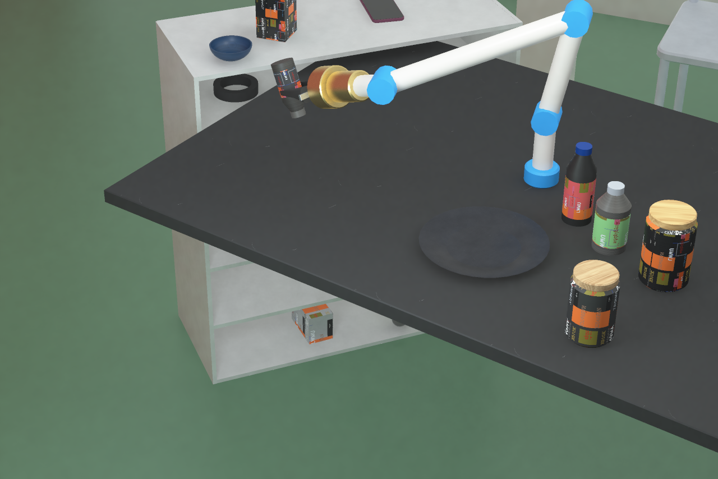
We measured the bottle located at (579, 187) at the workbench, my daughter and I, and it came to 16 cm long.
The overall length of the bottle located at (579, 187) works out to 16 cm.
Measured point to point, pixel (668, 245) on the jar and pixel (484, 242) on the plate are 34 cm apart.
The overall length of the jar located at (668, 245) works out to 16 cm.
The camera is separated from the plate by 252 cm.
